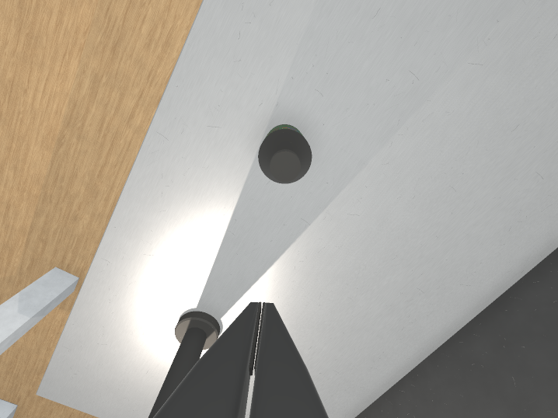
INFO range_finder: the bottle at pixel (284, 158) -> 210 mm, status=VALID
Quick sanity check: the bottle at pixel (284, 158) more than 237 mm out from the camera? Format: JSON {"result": false}
